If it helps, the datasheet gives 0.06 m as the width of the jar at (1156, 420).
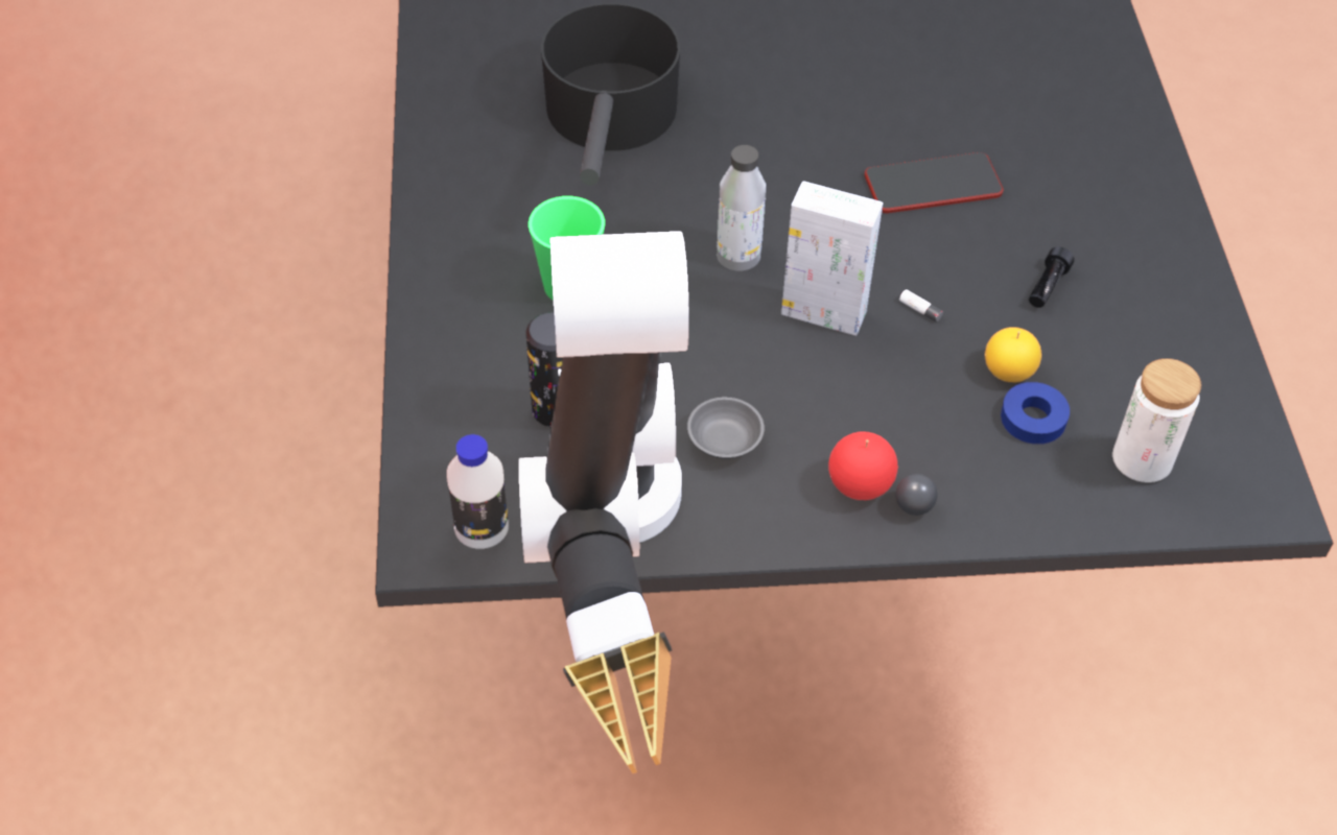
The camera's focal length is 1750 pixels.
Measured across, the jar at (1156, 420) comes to 0.06 m.
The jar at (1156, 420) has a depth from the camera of 1.71 m.
